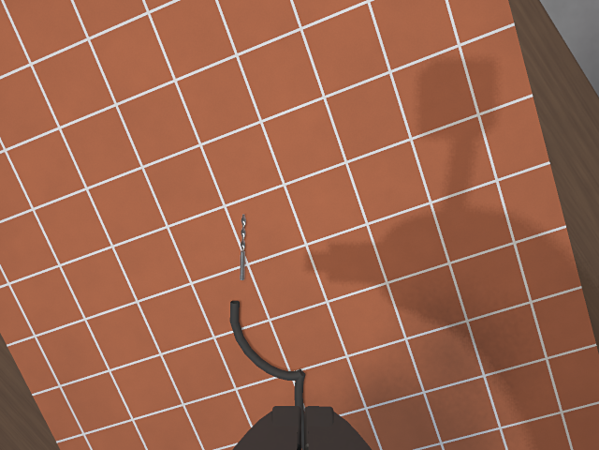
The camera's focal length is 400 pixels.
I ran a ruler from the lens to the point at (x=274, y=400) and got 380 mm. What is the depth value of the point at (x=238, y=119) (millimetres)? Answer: 333
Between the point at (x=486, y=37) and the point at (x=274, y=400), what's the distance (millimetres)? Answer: 359
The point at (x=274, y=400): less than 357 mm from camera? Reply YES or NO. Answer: NO
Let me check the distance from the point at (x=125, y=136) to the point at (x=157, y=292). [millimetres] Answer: 141
